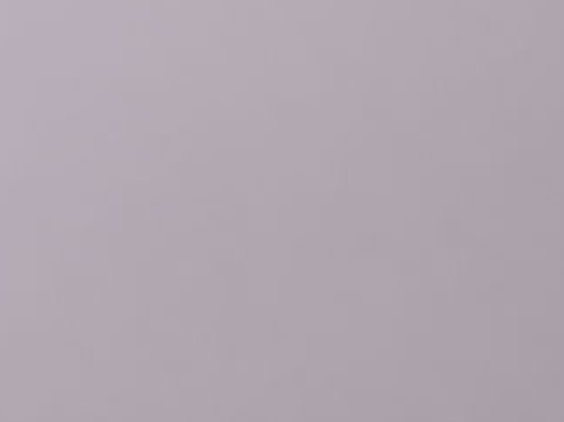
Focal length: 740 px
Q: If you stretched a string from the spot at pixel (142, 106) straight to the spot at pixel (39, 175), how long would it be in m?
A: 0.037
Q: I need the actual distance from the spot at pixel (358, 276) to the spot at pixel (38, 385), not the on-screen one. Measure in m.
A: 0.104
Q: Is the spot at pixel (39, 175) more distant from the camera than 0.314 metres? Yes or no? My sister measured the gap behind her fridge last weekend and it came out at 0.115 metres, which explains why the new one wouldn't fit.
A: no
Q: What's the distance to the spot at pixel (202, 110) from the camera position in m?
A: 0.222
